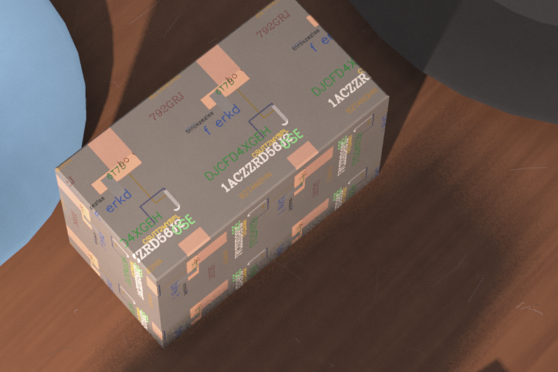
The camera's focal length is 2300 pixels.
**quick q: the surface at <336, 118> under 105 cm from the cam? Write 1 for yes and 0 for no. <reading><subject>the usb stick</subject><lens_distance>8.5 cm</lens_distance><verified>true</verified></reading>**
1

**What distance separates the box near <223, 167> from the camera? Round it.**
90 cm

